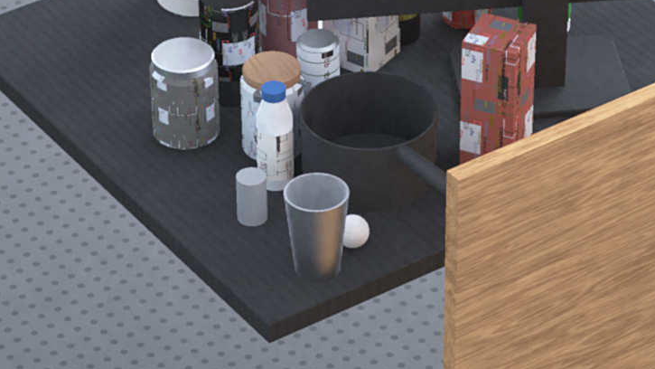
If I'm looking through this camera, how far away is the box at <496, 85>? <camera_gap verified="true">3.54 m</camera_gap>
3.54 m
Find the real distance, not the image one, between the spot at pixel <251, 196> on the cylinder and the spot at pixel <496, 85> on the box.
0.32 m
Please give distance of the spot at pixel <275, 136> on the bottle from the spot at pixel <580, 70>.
0.47 m
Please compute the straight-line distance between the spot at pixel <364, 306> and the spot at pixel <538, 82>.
0.87 m
